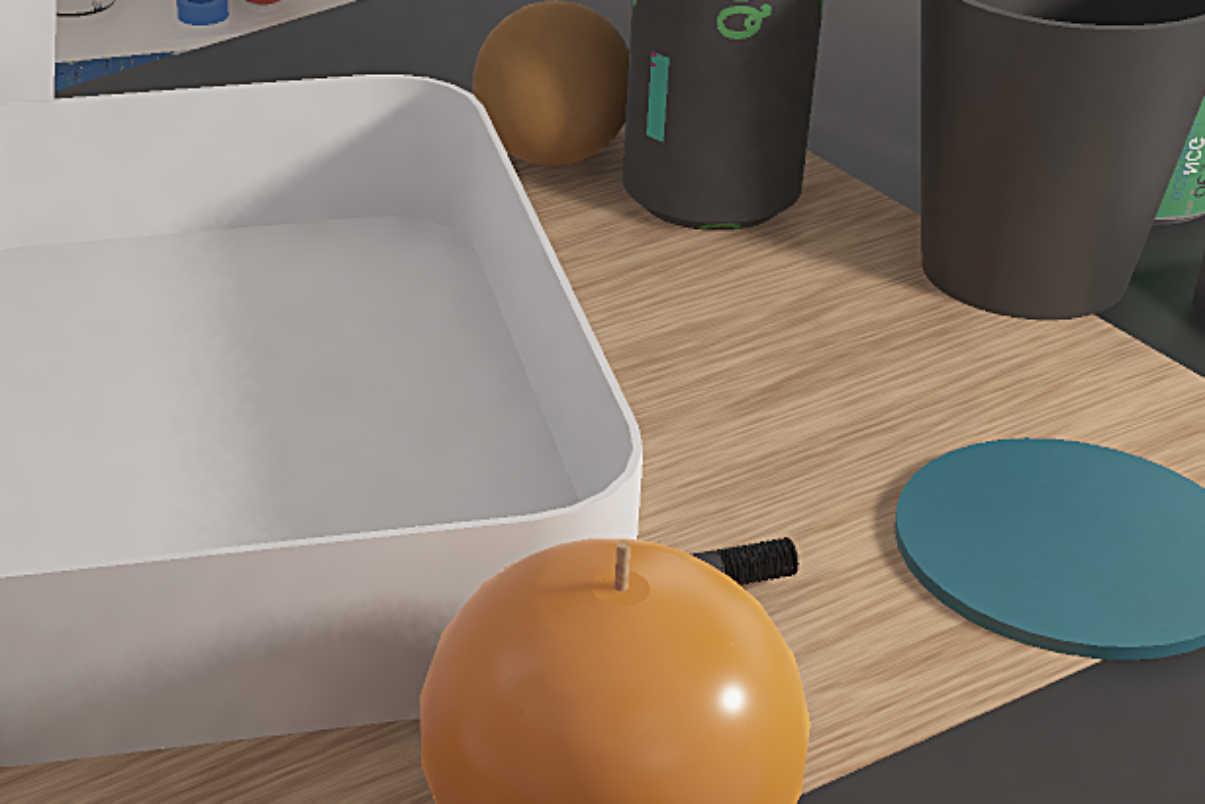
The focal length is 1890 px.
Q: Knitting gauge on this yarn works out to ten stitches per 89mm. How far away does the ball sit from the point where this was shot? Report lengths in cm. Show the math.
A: Real size ≈ 5.2 cm
Endpoints: (473, 83), (626, 83)
Size in pixels = 626 − 473 = 153 px
Distance from the camera = focal length × real size ÷ size in pixels = 1890 × 5.2 ÷ 153 = 64.2 cm
